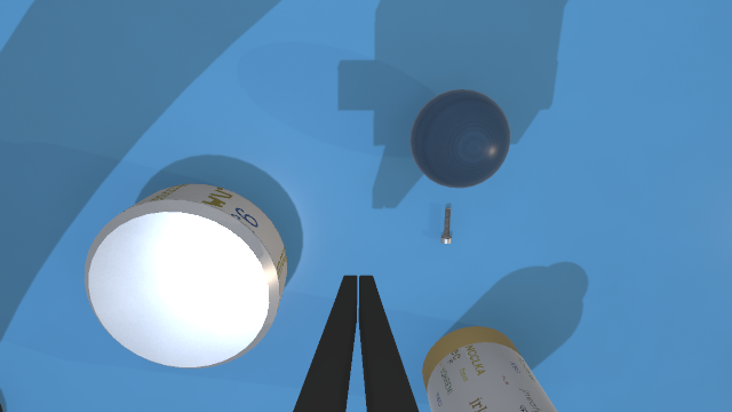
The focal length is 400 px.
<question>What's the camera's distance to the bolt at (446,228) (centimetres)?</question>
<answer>20.8 centimeters</answer>
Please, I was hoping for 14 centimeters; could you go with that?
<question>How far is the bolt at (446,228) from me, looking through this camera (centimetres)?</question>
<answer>20.8 centimeters</answer>
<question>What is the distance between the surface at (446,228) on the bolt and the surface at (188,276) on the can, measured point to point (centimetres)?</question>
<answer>12.5 centimeters</answer>
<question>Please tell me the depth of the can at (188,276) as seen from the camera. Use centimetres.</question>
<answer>17.4 centimeters</answer>
